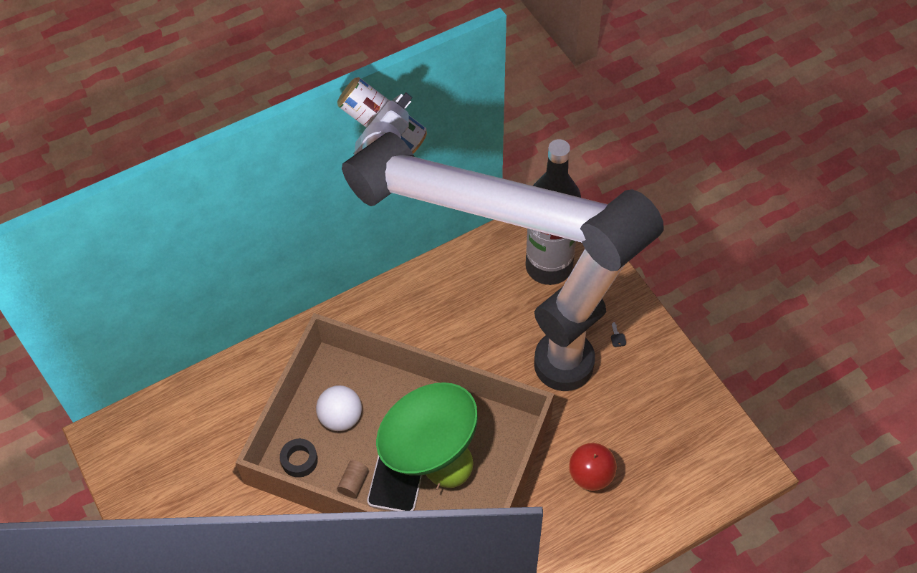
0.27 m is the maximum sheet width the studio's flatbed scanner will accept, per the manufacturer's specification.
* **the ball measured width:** 0.06 m
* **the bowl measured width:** 0.15 m
